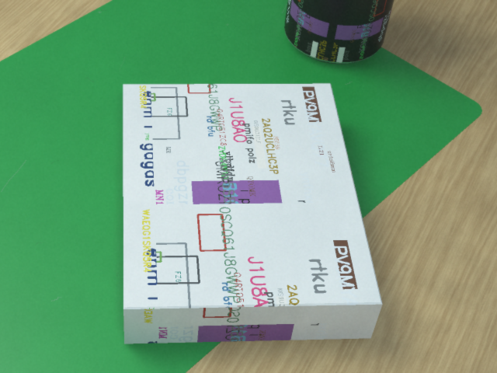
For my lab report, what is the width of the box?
13.3 centimetres.
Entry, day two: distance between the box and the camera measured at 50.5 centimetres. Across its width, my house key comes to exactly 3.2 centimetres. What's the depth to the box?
50.5 centimetres.
